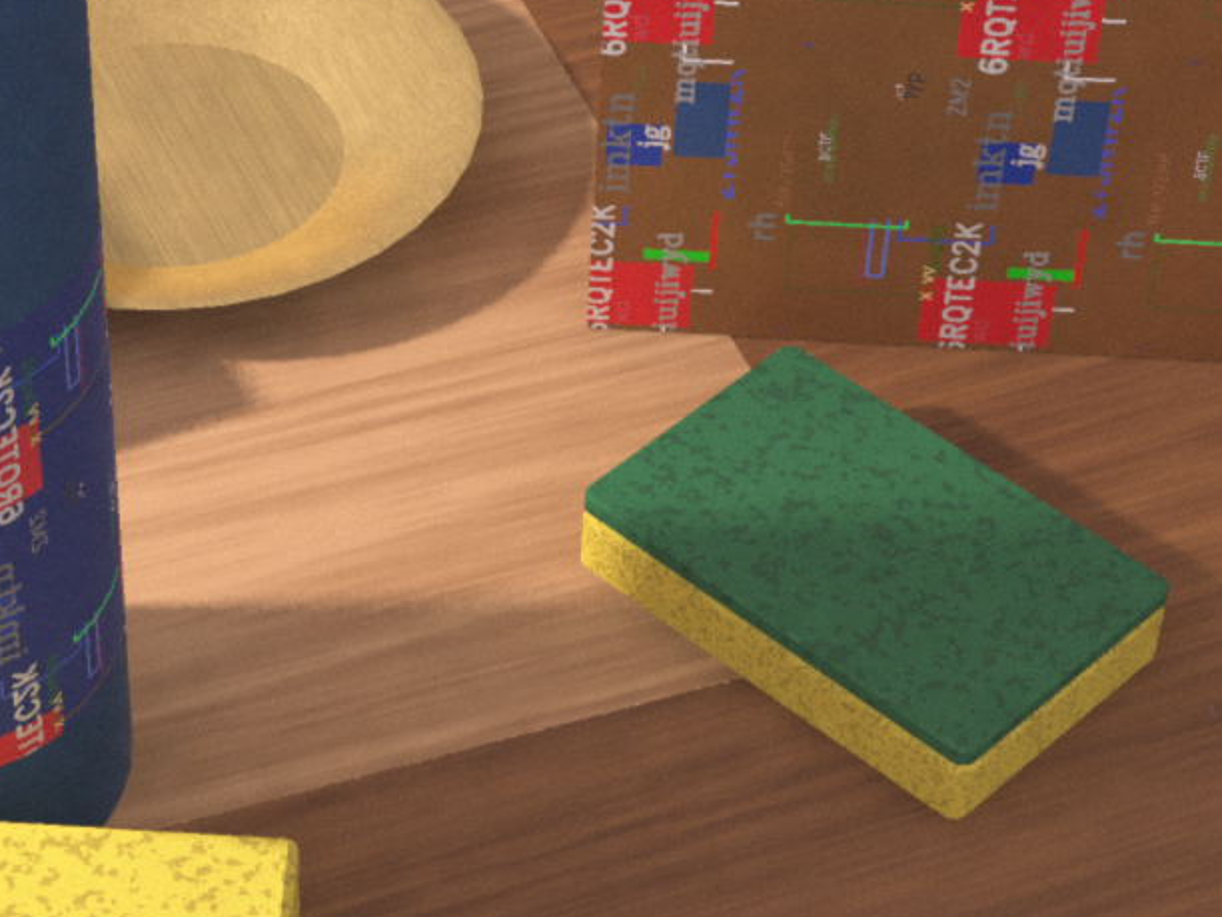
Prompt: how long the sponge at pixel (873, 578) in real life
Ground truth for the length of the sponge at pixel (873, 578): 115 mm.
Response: 115 mm

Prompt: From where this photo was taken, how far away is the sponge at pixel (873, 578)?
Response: approximately 844 mm

